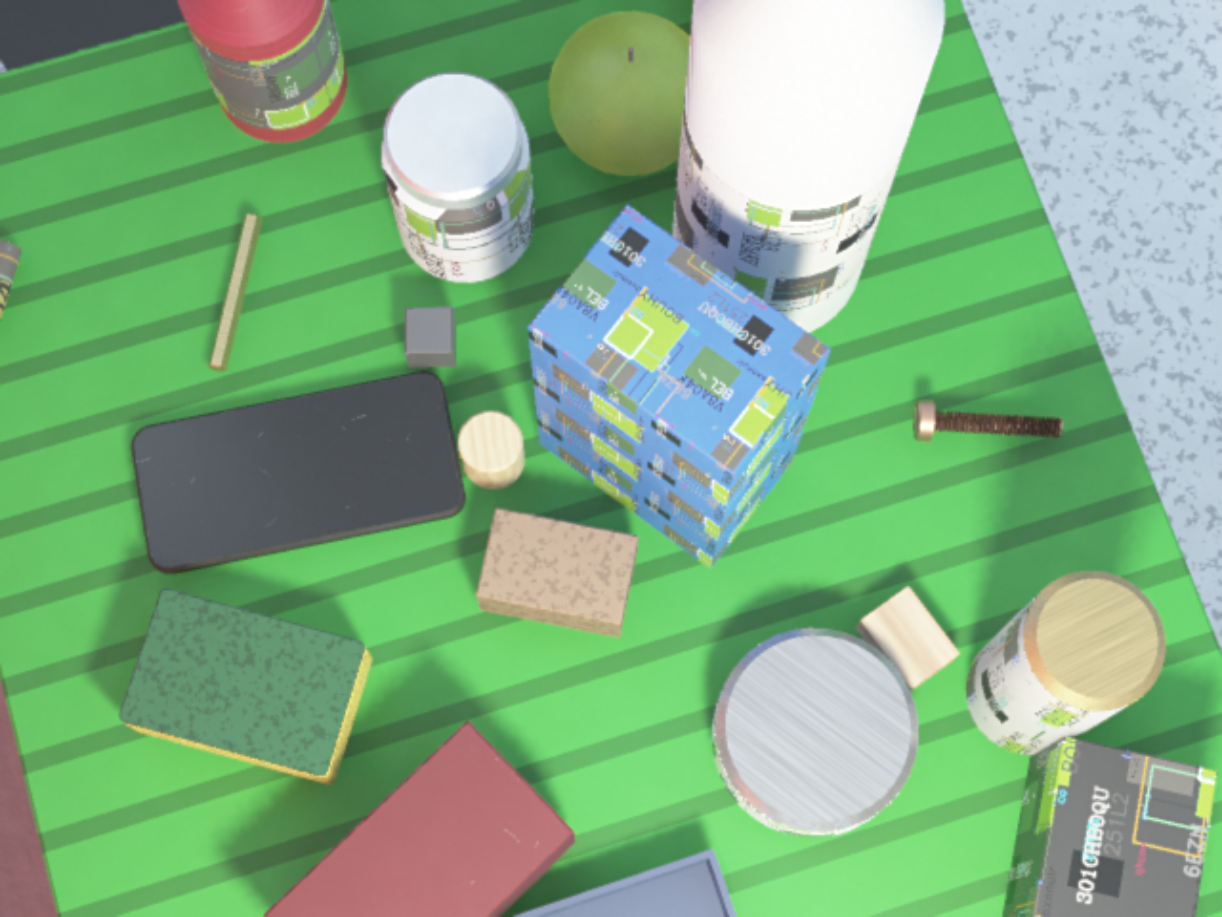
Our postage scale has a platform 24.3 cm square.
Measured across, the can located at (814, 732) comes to 8.5 cm.
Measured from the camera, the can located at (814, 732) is 84.9 cm away.
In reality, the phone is 6.7 cm wide.
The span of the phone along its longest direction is 14.1 cm.
